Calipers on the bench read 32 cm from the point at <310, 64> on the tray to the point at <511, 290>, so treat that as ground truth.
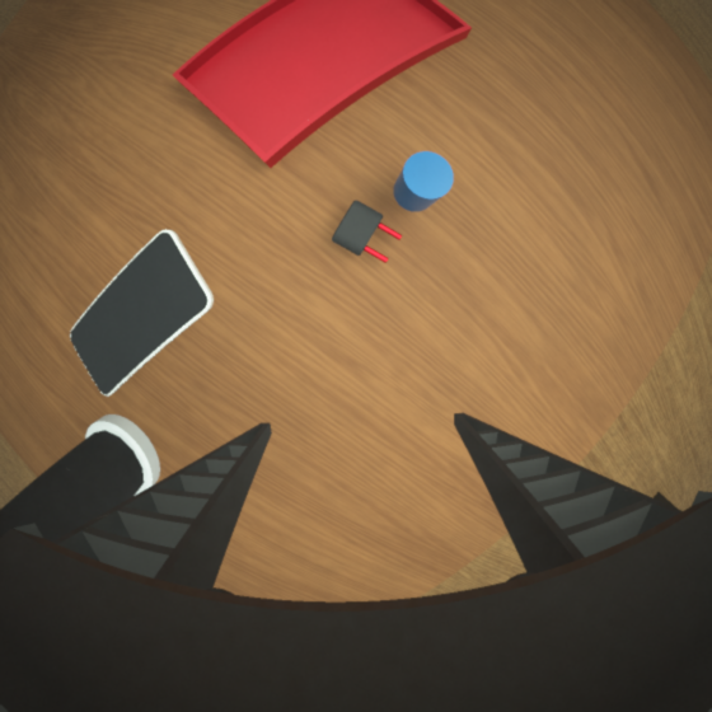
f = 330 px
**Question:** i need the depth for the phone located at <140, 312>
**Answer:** ~29.8 cm

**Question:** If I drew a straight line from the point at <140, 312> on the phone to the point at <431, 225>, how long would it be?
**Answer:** ~31.6 cm

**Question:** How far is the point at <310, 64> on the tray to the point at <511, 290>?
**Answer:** 32 cm

